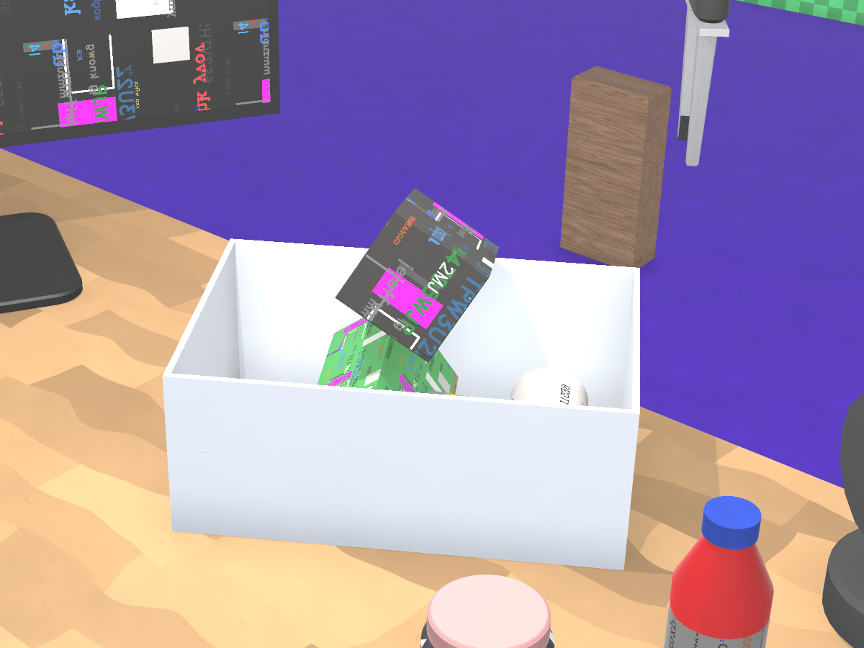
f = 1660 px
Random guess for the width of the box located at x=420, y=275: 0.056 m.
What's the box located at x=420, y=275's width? Around 0.073 m across.
